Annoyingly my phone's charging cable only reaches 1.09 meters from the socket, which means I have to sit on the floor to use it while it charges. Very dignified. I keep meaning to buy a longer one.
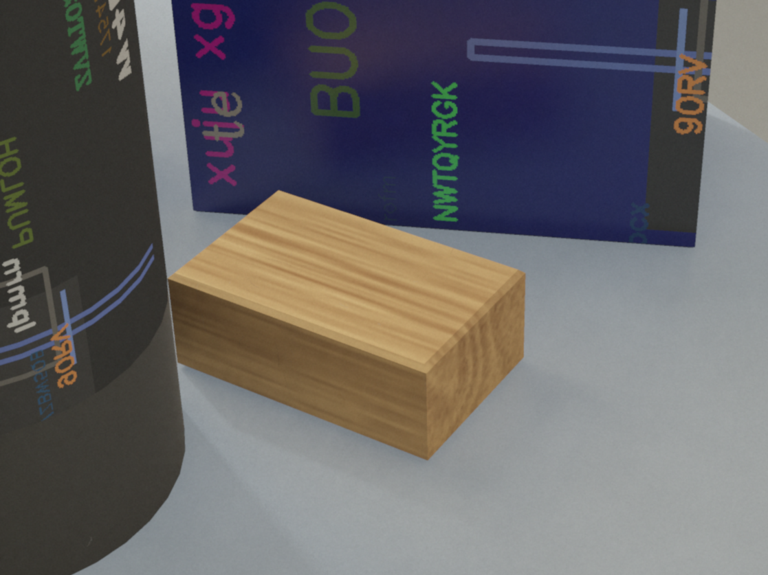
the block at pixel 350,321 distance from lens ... 0.38 meters
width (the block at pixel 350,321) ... 0.05 meters
